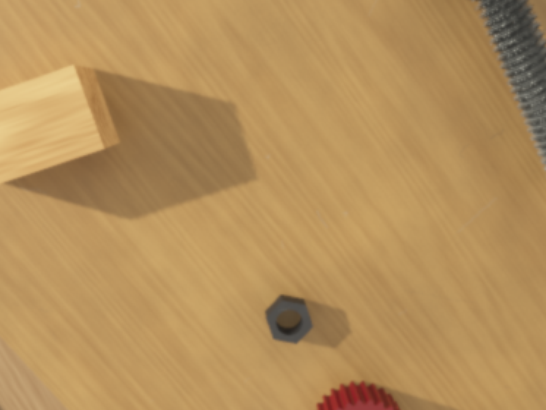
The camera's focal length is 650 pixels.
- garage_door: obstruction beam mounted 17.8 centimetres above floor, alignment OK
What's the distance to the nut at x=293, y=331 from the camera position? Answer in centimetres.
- Around 30.1 centimetres
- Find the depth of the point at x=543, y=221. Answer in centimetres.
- Around 30.4 centimetres
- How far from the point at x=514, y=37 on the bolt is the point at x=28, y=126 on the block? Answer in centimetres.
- Around 19 centimetres
